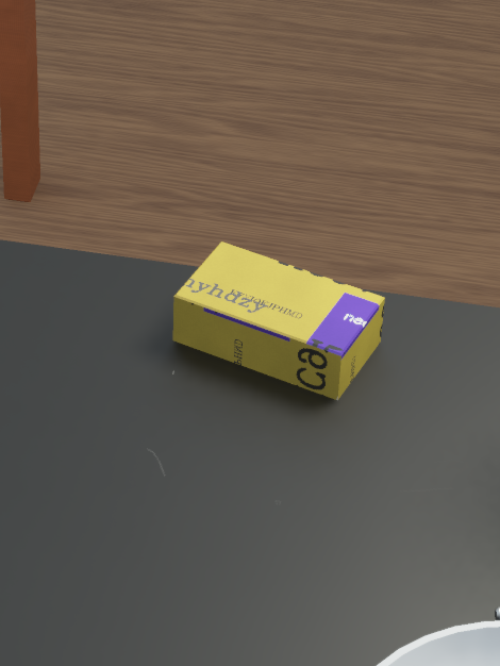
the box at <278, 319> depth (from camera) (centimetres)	96.3
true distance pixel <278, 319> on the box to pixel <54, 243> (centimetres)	160.5
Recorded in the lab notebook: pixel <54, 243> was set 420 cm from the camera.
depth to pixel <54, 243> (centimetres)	420
